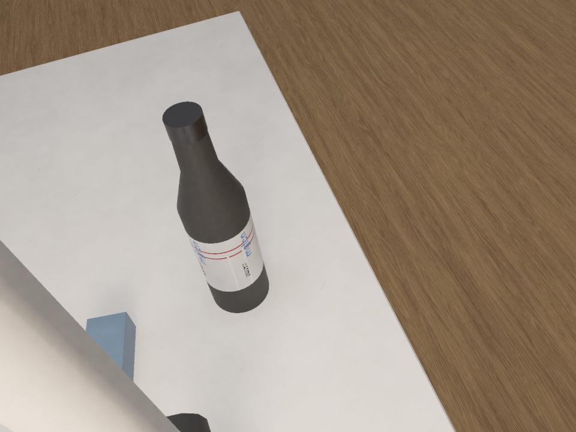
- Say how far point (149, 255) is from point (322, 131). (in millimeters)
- Around 1549 mm, point to point.
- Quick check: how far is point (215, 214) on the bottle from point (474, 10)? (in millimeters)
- My estimate is 2435 mm.
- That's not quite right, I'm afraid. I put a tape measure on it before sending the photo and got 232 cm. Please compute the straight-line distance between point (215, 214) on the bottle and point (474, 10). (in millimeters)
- I get 2320 mm.
